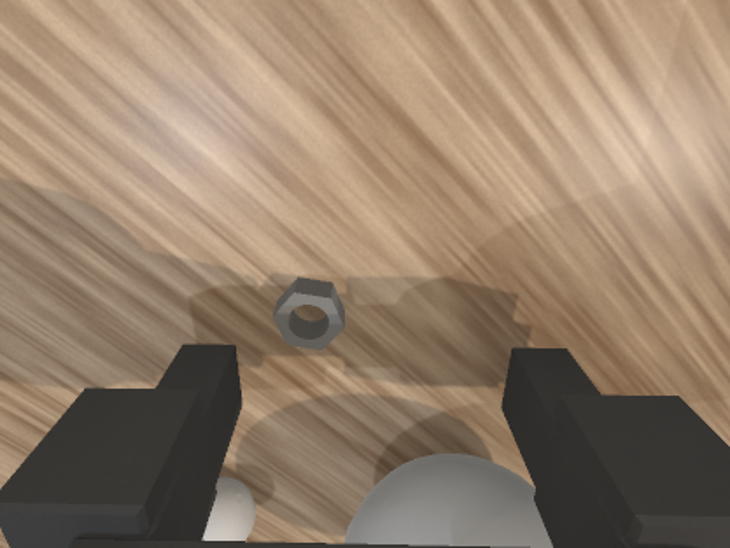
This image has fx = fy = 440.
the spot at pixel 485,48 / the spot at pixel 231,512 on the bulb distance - 14.2 centimeters
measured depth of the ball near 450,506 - 10.7 centimeters
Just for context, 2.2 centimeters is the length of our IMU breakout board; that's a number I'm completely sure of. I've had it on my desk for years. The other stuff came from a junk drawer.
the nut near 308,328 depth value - 11.8 centimeters
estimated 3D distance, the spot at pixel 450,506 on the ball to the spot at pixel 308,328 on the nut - 5.5 centimeters
